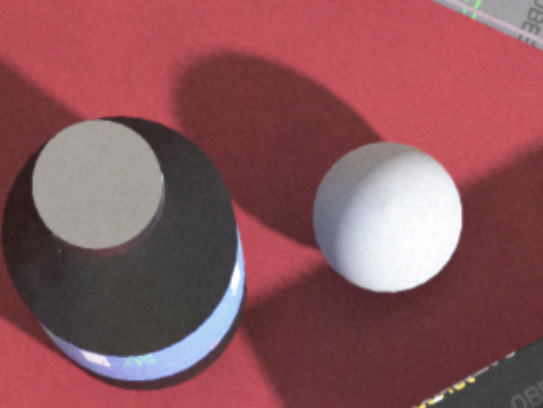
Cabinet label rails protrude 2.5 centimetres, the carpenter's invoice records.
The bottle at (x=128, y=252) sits 89.2 centimetres from the camera.
